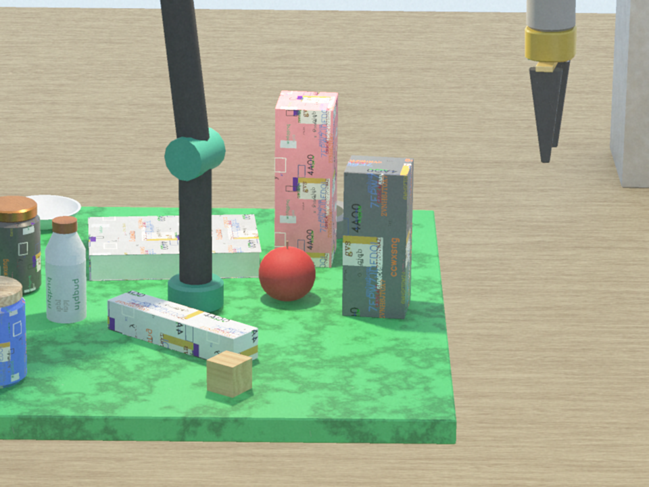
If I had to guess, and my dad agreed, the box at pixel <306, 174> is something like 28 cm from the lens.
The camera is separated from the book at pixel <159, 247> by 365 cm.
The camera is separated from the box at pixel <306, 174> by 365 cm.
